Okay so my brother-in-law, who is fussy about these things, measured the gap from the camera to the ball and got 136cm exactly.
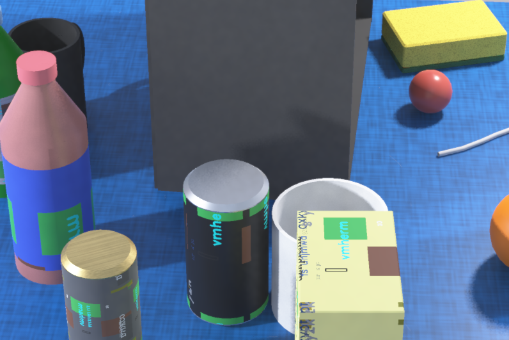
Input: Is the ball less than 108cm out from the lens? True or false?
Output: false
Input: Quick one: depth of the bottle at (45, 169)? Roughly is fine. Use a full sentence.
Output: In camera coordinates, the bottle at (45, 169) has a depth of 110cm.
